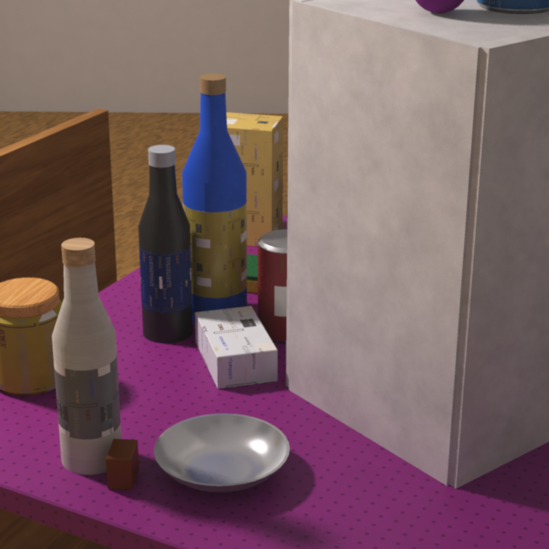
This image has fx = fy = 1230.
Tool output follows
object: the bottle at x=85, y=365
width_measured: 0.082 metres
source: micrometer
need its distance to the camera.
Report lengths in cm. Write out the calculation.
Real size ≈ 8.2 cm (your figure)
Endpoints: (53, 358), (116, 354)
Size in the image = √((116 − 53)² + (358 − 354)²) = 63 px
Depth = focal length × real size ÷ size in the image = 1230 × 8.2 ÷ 63 = 160.1 cm
